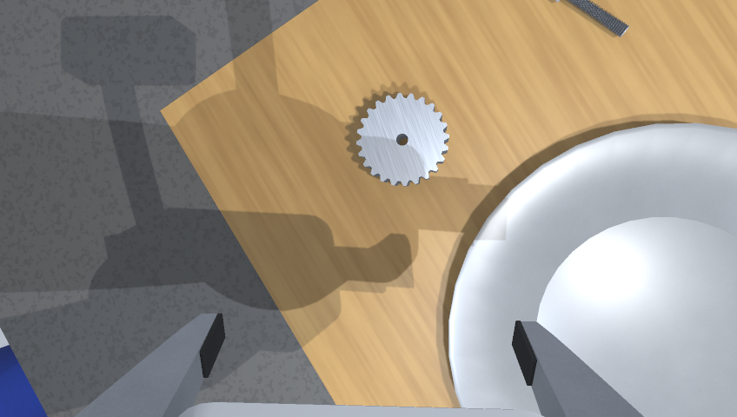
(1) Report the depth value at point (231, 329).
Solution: 33.3 centimetres
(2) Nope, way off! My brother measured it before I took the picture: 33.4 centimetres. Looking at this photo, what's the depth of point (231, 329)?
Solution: 33.4 centimetres
